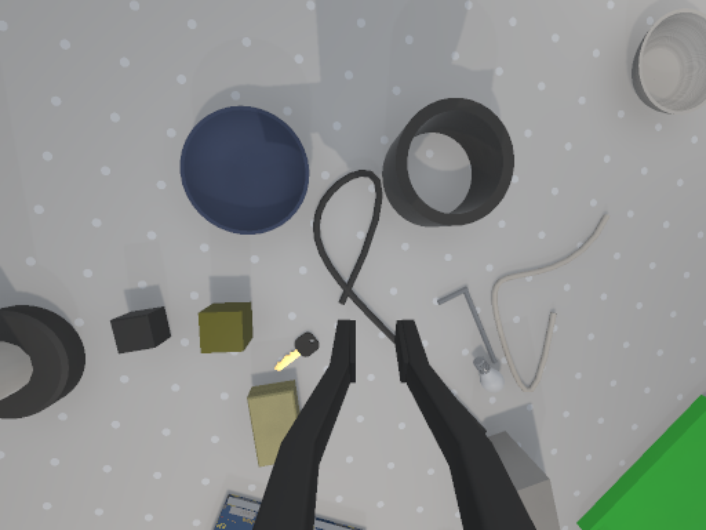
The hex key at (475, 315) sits 28 centimeters from the camera.
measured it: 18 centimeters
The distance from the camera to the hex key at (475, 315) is 18 centimeters.
